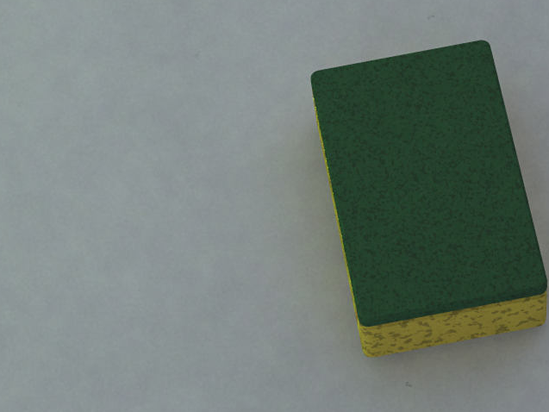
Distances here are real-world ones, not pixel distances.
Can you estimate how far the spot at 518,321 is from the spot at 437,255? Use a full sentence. The straight-line distance between the spot at 437,255 and the spot at 518,321 is 3.9 centimeters.
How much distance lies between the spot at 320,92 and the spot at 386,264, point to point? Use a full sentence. Measured point to point, the spot at 320,92 and the spot at 386,264 are 7.2 centimeters apart.
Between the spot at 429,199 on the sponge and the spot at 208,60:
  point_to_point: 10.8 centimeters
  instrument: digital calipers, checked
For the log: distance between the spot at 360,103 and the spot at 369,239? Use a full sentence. The spot at 360,103 and the spot at 369,239 are 4.9 centimeters apart.
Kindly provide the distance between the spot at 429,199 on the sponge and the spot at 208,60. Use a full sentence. Measured in 3D, the distance from the spot at 429,199 on the sponge to the spot at 208,60 is 10.8 centimeters.
